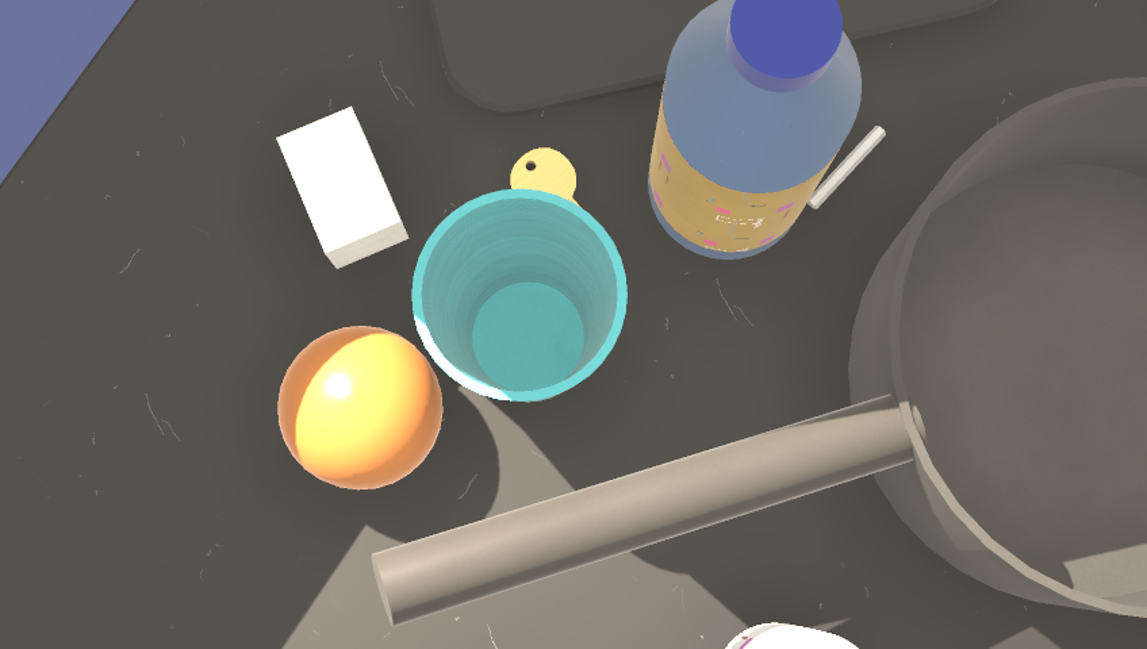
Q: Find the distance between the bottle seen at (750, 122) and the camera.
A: approximately 0.477 meters
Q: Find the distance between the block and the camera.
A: approximately 0.594 meters
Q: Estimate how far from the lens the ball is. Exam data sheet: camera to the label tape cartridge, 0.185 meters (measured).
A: approximately 0.557 meters
